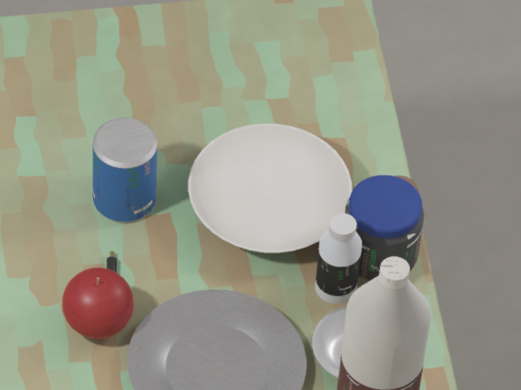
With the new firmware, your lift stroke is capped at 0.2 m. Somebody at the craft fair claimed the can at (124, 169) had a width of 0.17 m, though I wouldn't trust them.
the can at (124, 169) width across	0.07 m
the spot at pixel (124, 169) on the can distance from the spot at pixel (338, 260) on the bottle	0.27 m
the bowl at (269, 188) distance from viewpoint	3.43 m
